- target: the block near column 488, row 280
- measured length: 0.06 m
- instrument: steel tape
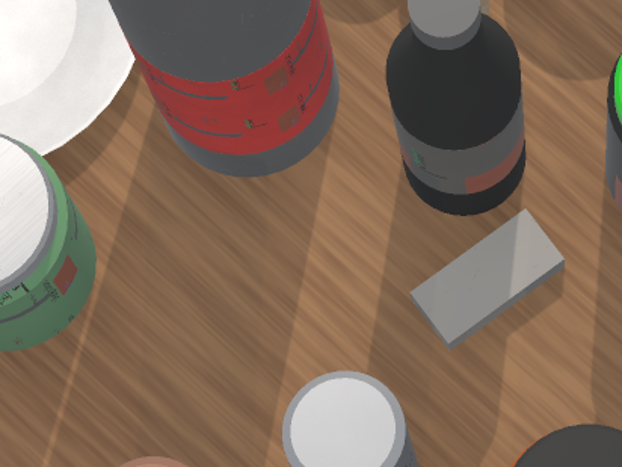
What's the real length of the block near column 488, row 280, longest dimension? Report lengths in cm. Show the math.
True size = 6.0 cm (from the question)
Answer: 6.0 cm
